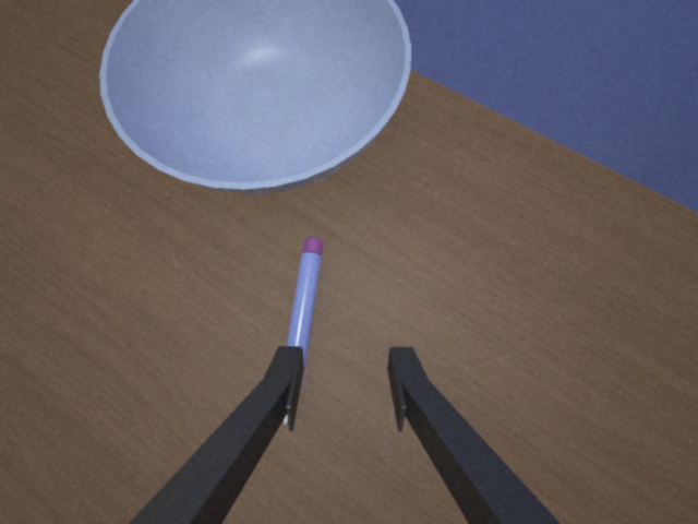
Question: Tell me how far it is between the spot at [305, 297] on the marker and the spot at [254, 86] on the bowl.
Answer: 148 mm

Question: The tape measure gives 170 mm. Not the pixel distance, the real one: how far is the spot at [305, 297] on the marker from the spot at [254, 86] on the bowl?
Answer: 170 mm

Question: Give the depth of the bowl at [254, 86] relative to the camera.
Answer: 216 mm

